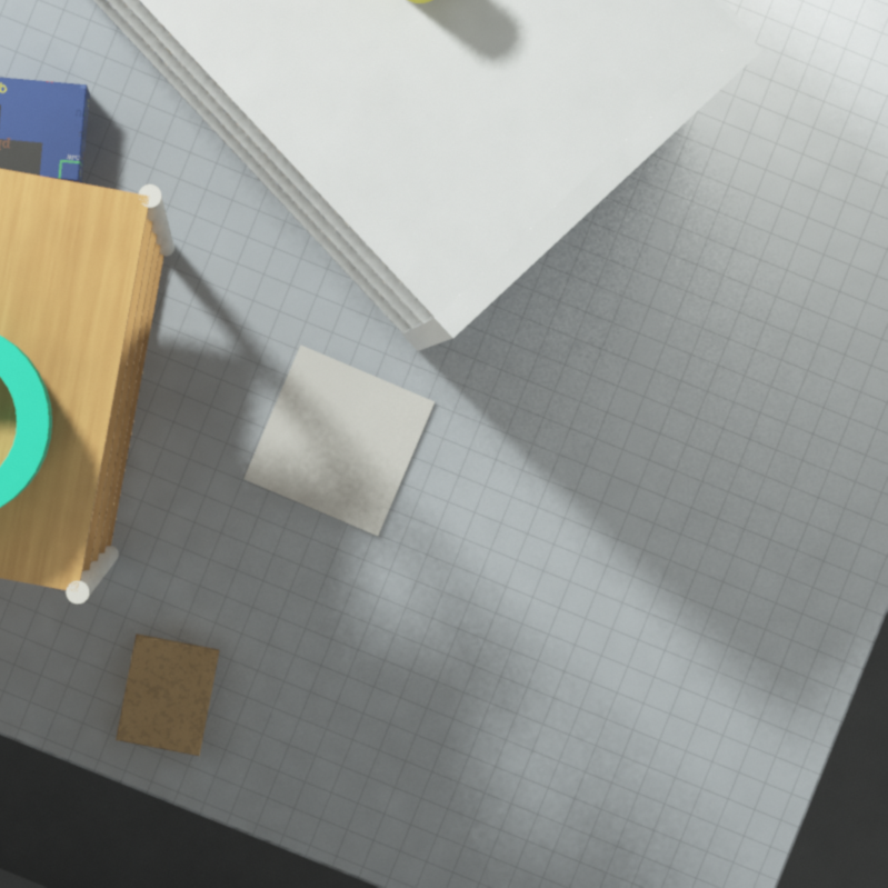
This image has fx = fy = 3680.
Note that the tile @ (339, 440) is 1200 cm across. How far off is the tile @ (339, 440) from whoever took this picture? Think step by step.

1200 cm can't be right, so I'll go by the picture.
Physical size ≈ 10.6 cm
Edge pixels: (273, 412), (406, 468)
Apparent size = sqrt((406 - 273)^2 + (468 - 412)^2) = 144 px
Distance from the camera = focal length * physical size / apparent size = 3680 * 10.6 / 144 = 270.9 cm
